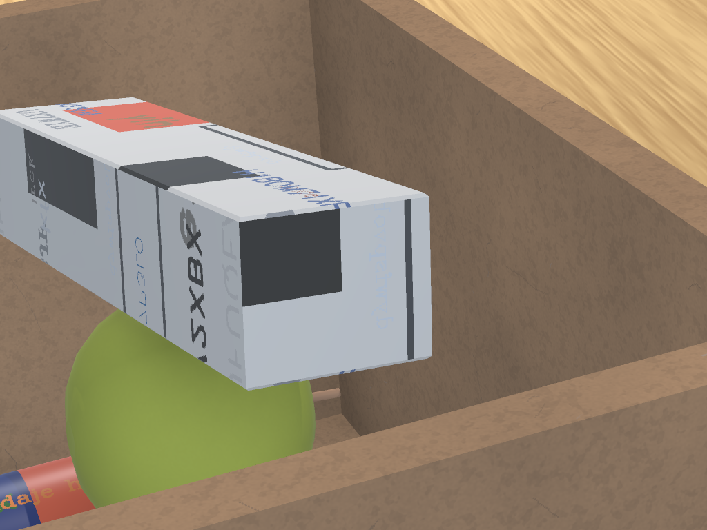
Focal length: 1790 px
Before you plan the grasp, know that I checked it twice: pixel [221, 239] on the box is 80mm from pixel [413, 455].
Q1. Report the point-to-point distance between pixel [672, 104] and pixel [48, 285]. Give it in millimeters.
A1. 371

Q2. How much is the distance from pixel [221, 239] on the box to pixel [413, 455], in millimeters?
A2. 80

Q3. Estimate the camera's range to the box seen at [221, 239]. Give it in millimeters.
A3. 334

